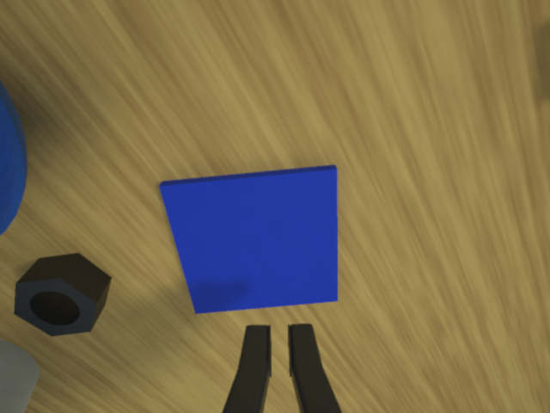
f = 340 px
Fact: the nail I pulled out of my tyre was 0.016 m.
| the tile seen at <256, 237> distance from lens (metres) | 0.177 |
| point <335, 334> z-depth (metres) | 0.223 |
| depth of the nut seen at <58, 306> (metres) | 0.192 |
